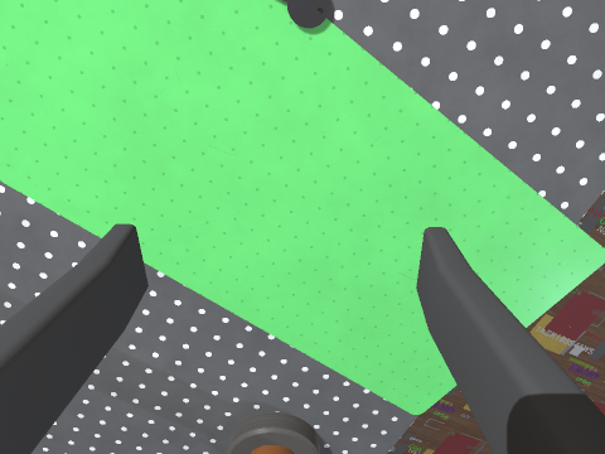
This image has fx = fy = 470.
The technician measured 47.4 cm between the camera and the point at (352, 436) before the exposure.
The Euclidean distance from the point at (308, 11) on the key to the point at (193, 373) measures 32.2 cm.
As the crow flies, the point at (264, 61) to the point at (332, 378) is 28.5 cm.
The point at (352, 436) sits 47.4 cm from the camera.
